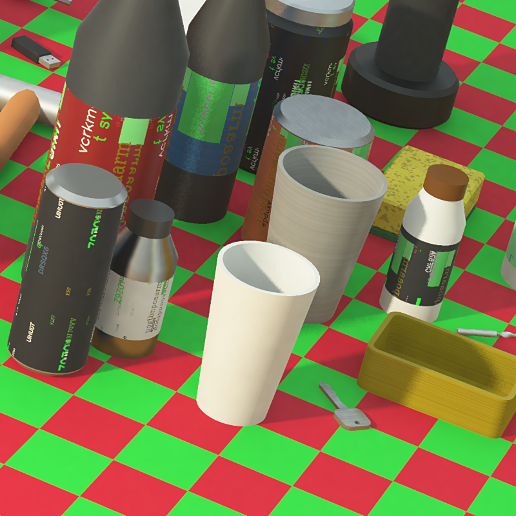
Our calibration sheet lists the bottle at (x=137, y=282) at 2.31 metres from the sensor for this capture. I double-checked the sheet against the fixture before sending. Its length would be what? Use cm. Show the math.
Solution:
Depth = 231.0 cm (given)
Edge pixels: (120, 357), (159, 201)
Apparent span = √((159 - 120)² + (357 - 201)²) = 161 px
Focal length ≈ 3130 px
True span = depth · apparent span / focal length = 231.0 · 161 / 3130 = 11.9 cm
